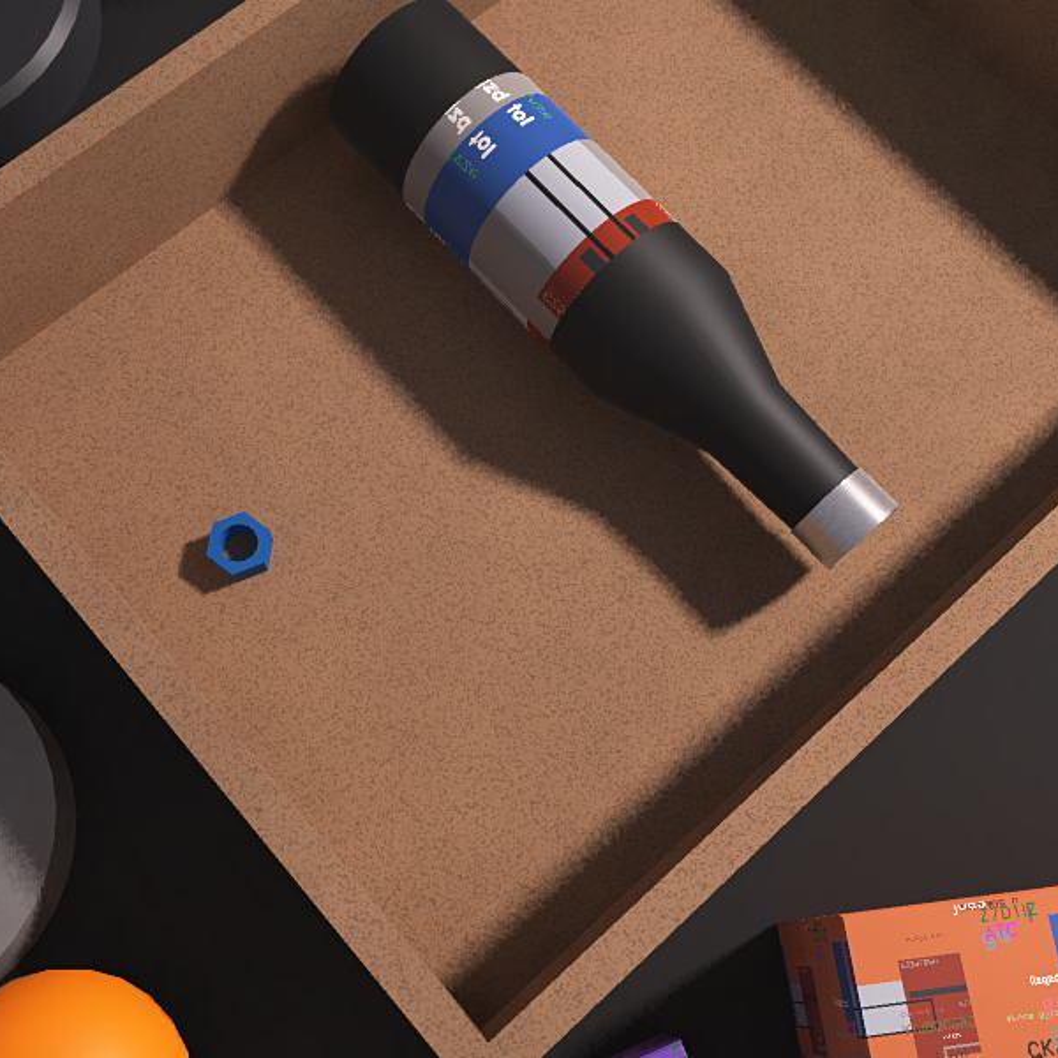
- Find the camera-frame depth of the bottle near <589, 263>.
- About 42.7 cm
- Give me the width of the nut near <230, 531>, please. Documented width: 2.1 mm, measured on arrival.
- Roughly 2.1 cm. The 2.1 mm figure must have the wrong number or unit.
